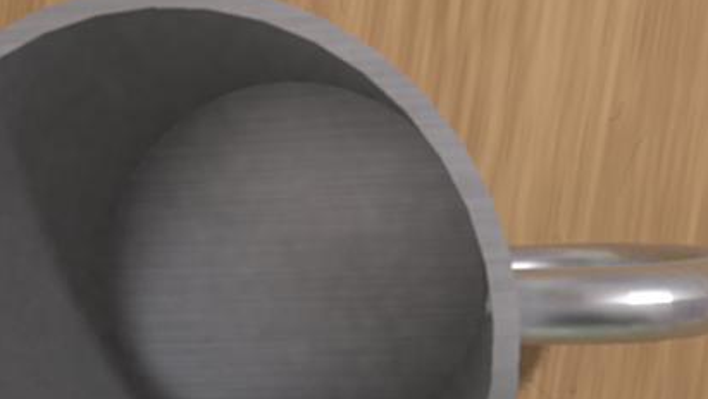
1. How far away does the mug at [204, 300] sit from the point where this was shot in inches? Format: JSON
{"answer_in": 9}
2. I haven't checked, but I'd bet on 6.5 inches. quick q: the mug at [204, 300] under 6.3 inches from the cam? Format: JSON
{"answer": false}
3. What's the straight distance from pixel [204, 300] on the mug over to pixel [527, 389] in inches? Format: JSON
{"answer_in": 2.7}
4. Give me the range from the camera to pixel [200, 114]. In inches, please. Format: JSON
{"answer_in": 8.9}
